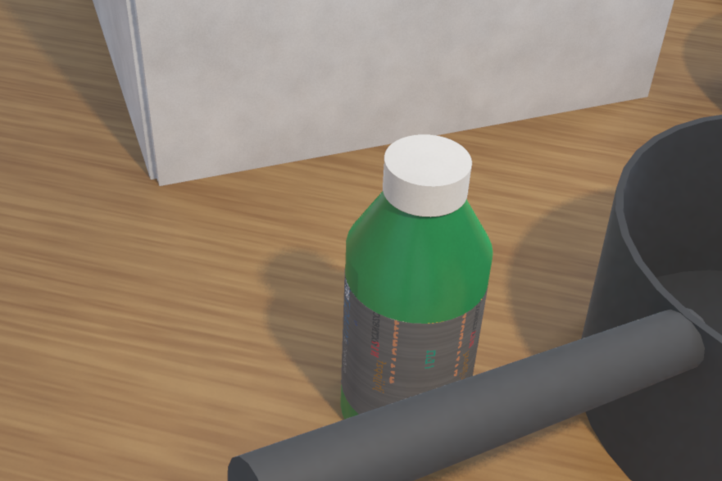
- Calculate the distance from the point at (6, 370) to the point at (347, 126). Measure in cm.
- 22.7 cm.
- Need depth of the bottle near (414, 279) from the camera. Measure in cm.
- 32.8 cm.
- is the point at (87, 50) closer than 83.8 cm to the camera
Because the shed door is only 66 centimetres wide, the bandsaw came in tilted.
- Yes.
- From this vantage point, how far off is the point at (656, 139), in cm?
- 40 cm.
